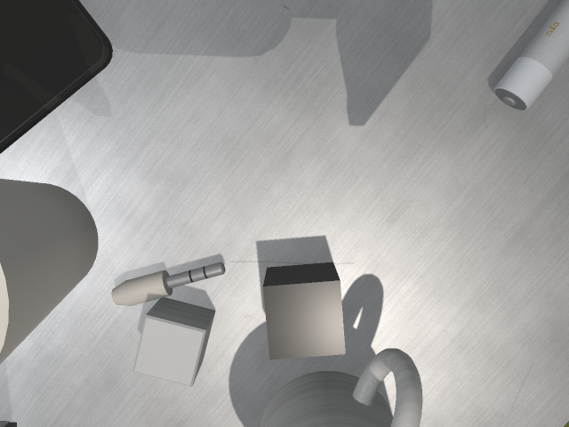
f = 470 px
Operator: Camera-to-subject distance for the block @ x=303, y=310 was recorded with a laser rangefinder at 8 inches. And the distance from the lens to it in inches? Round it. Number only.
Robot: 8
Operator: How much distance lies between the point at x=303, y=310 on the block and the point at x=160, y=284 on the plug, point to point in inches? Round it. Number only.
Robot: 3
